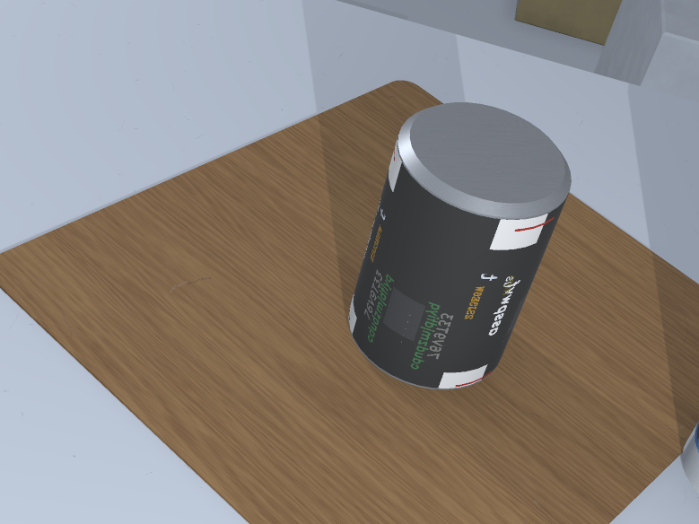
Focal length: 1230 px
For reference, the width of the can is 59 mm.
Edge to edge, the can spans 59 mm.
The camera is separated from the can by 406 mm.
